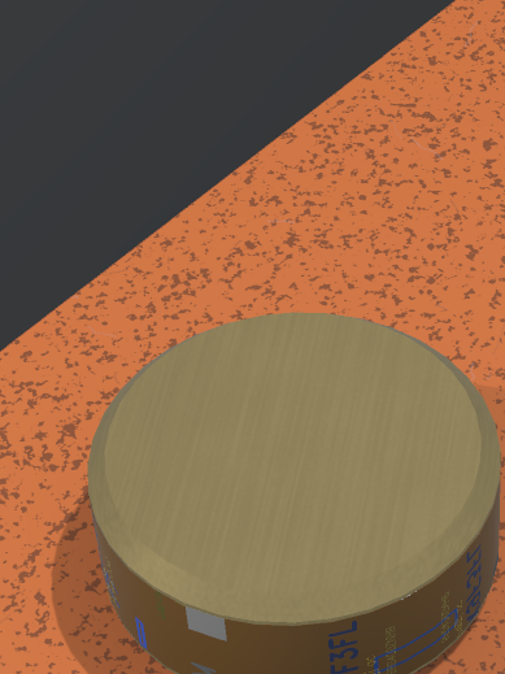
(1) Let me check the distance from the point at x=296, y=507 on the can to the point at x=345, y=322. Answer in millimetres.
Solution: 53 mm
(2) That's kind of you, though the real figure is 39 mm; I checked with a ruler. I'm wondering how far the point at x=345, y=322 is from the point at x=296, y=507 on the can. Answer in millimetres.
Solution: 39 mm
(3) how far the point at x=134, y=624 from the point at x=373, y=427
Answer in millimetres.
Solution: 47 mm
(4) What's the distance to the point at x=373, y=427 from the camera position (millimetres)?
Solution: 329 mm
